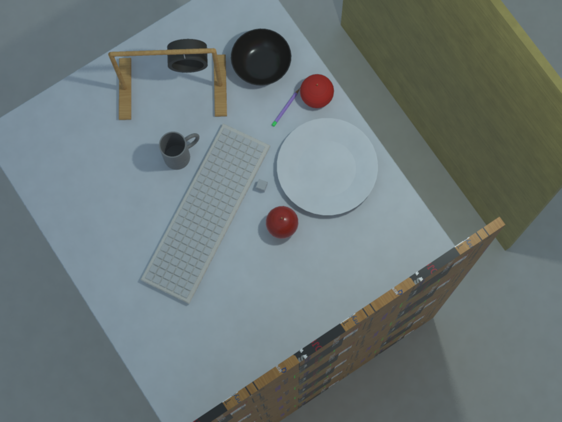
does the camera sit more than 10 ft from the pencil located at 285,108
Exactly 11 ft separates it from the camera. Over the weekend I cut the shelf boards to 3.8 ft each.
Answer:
Yes.
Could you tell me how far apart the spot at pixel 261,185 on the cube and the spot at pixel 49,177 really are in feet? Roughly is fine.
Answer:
2 ft.
